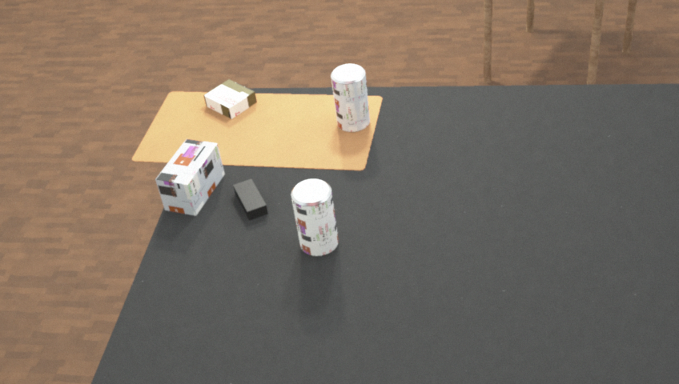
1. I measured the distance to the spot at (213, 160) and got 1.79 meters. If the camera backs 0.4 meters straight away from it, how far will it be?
2.19 meters
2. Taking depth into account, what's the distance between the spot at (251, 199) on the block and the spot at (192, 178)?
about 0.12 meters
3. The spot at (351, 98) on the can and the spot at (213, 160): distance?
about 0.32 meters
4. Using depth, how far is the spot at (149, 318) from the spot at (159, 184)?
about 0.3 meters
